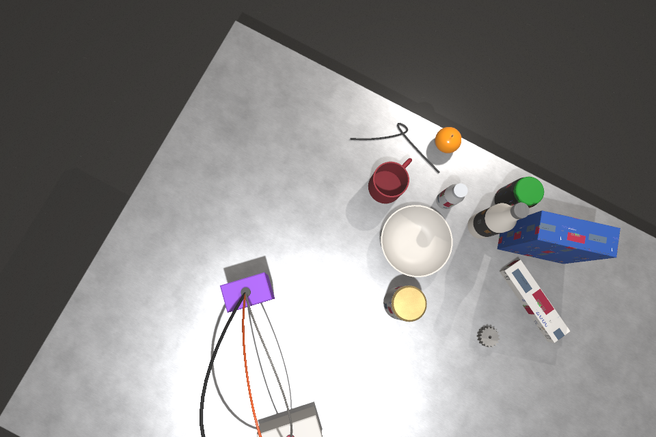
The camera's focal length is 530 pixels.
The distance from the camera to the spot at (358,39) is 211 cm.
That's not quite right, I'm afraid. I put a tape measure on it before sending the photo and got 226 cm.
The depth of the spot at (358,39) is 226 cm.
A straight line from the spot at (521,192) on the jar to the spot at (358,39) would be 130 cm long.
